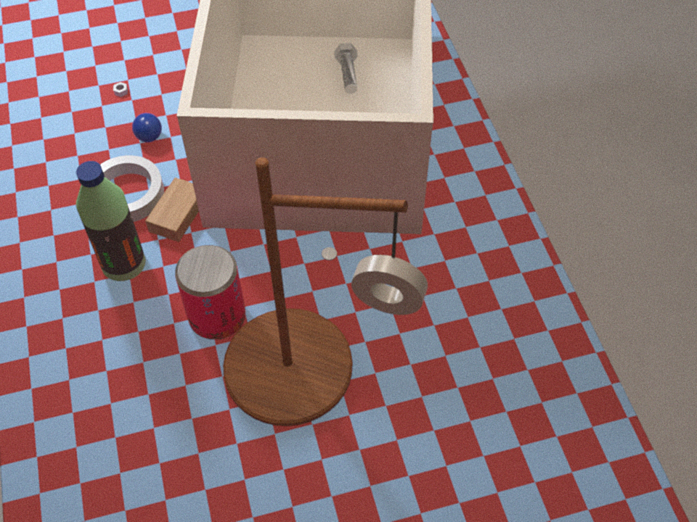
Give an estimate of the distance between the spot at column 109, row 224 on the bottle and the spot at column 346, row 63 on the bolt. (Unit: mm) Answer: 484 millimetres
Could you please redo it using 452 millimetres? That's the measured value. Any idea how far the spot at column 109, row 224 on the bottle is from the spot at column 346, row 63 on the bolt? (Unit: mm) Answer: 452 millimetres
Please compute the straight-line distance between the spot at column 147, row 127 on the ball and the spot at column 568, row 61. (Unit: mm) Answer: 1441 millimetres
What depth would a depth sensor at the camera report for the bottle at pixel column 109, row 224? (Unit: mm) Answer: 1014 millimetres
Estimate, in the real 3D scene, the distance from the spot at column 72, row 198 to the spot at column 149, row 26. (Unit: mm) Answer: 340 millimetres
